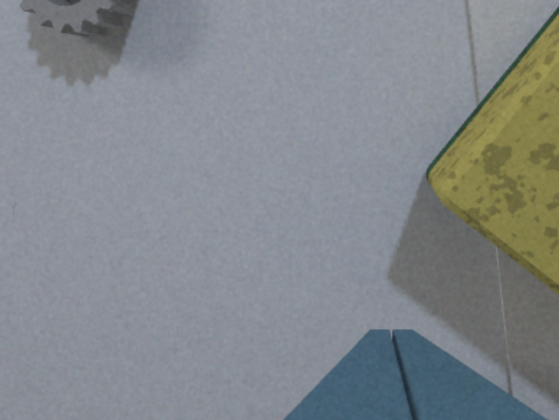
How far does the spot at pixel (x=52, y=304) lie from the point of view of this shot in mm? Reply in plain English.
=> 180mm or so.
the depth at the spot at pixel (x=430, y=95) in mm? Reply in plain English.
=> Approximately 149mm.
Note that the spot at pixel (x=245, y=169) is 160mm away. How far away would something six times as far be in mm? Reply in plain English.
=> It works out to 960mm.
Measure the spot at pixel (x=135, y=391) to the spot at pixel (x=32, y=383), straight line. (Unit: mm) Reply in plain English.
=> I get 32mm.
